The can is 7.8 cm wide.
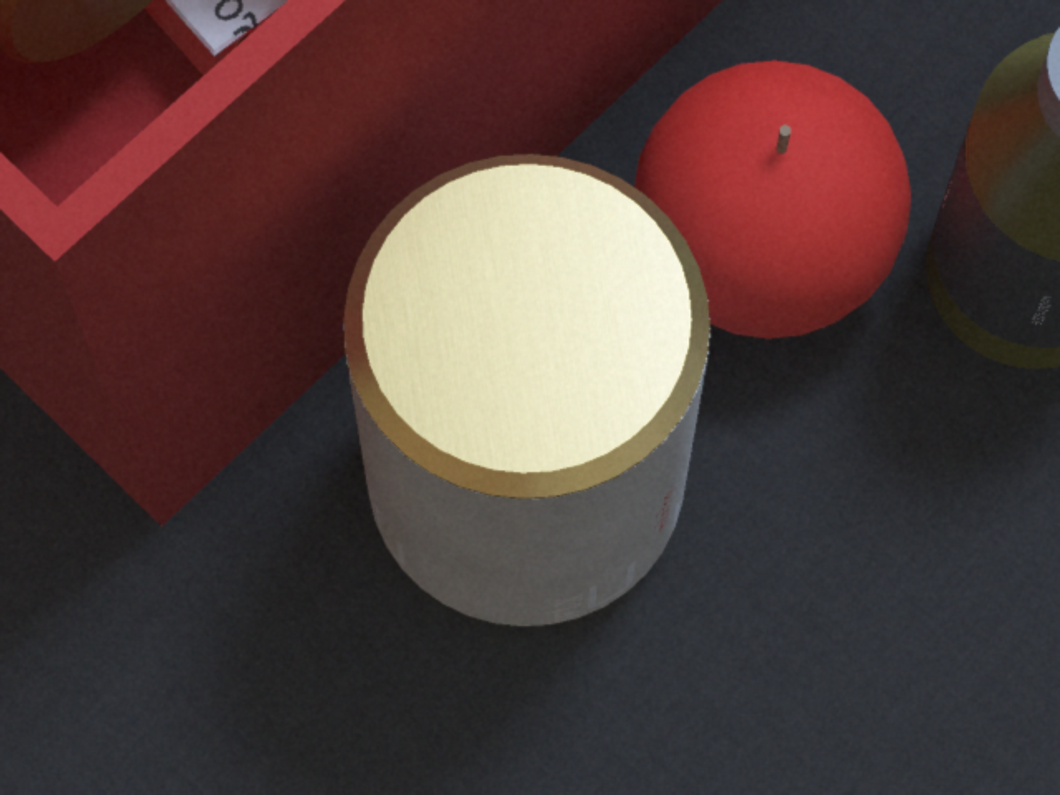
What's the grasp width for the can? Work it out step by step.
True span ≈ 7.8 cm, as given
There's nothing to calculate: the width is 7.8 cm.
